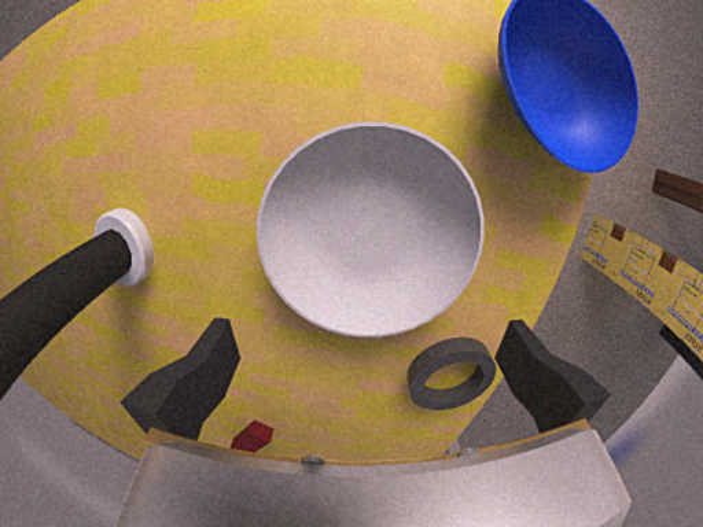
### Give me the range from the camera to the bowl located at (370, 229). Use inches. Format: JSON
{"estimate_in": 9.2}

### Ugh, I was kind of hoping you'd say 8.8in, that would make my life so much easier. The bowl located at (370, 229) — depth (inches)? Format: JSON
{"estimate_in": 9.2}

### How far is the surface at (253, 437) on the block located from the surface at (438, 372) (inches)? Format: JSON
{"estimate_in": 11.6}

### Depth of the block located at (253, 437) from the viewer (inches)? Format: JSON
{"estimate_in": 13.8}

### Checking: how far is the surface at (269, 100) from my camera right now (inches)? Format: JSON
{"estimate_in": 7.6}

